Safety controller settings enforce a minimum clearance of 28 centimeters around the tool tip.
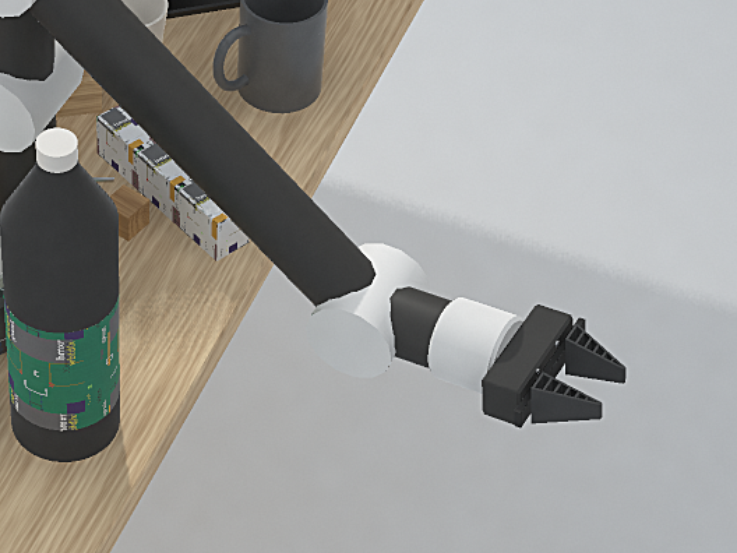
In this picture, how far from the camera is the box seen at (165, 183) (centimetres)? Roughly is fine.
208 centimeters
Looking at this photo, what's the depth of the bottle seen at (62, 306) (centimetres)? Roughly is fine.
178 centimeters
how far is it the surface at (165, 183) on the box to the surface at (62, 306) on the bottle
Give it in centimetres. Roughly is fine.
32 centimeters
